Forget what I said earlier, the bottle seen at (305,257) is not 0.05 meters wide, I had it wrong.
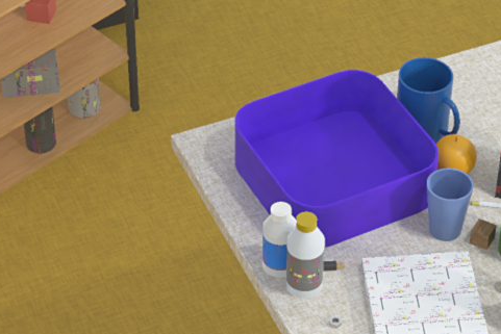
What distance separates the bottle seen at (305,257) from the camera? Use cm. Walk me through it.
True size ≈ 5.3 cm
Edges: (286, 254), (323, 256)
Apparent size = √((323 - 286)² + (256 - 254)²) = 37 px
Focal length ≈ 1880 px
Depth = focal length · true size / apparent size = 1880 · 5.3 / 37 = 269.3 cm
